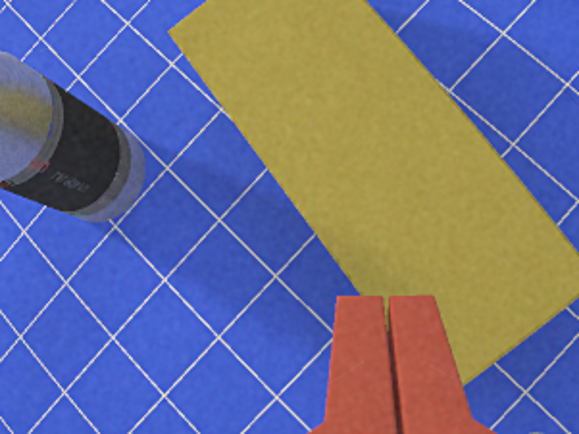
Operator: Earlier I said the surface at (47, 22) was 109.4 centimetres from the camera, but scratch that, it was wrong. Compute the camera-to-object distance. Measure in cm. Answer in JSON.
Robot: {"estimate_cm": 36.8}
